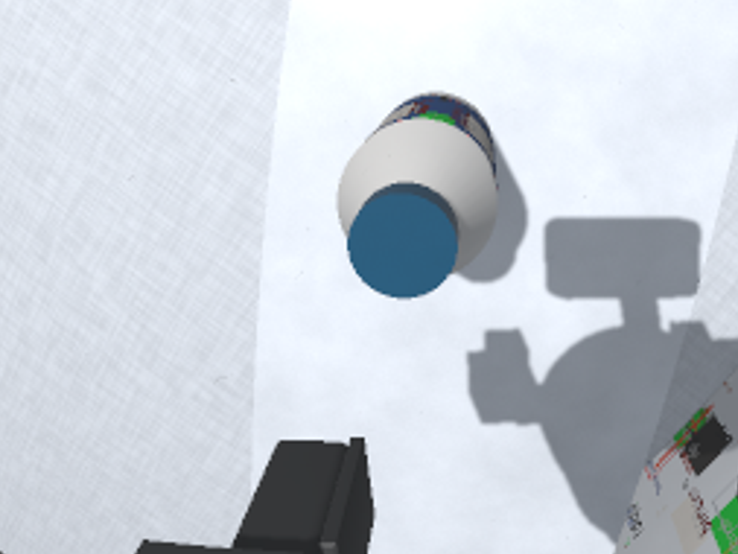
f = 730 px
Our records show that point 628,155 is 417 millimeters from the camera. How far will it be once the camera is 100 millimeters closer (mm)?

317

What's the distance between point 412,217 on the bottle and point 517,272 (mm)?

215

